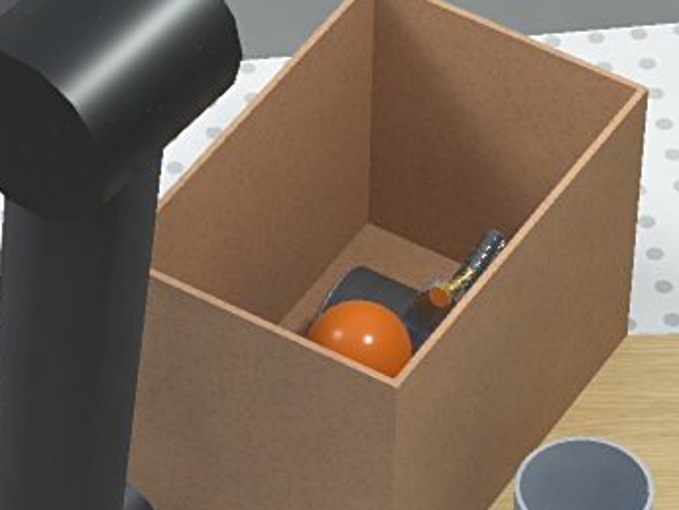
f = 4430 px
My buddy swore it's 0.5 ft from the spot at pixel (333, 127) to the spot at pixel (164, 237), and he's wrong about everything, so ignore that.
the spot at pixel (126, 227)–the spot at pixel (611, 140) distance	1.6 ft.
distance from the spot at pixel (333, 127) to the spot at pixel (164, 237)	0.7 ft.
